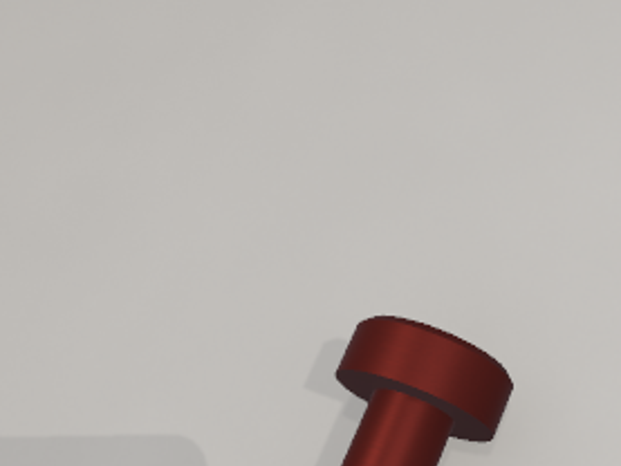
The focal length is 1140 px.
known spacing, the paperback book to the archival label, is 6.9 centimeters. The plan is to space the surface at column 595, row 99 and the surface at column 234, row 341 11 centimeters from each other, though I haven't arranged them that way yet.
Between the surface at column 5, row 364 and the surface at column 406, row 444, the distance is 8.3 centimeters.
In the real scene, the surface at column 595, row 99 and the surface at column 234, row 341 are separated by 6.8 centimeters, point to point.
